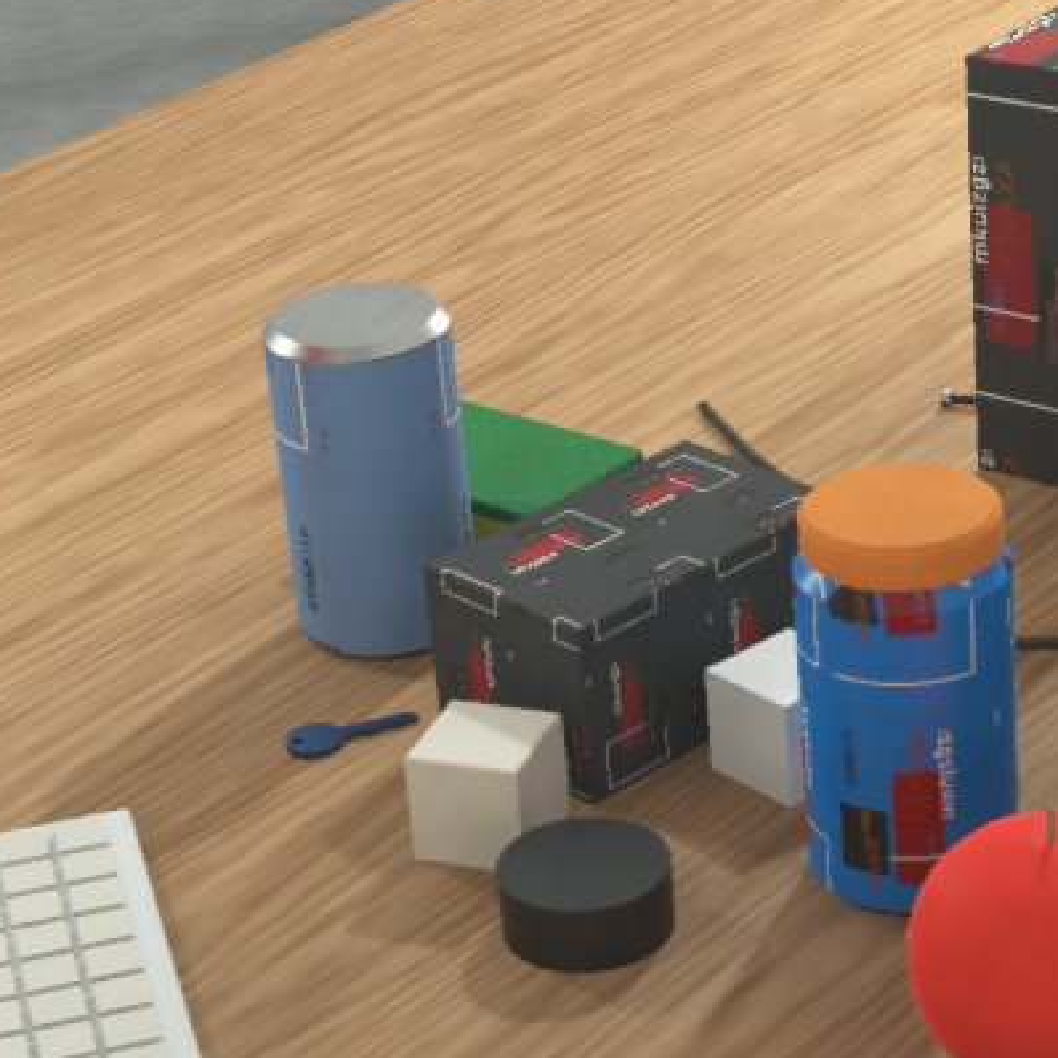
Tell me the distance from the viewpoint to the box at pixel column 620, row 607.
1.091 m
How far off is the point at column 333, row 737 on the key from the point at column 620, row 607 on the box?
0.125 m
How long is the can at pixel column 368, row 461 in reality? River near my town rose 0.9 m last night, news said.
0.133 m
